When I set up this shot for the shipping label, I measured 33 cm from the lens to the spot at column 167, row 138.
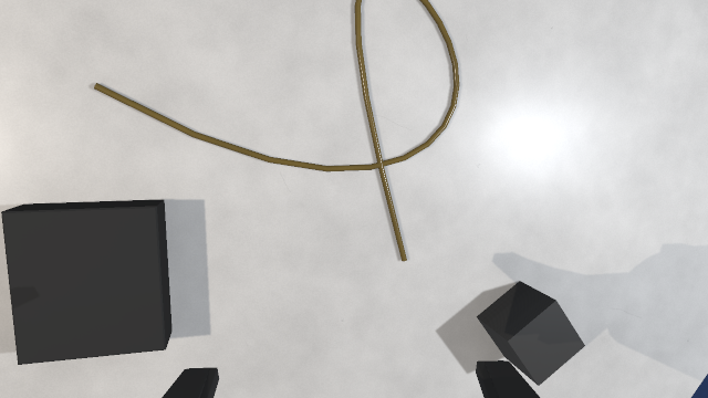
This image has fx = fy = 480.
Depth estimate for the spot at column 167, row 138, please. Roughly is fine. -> 33 cm
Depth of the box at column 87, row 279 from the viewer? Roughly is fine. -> about 30 cm
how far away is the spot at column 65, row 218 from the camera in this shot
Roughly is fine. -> about 29 cm
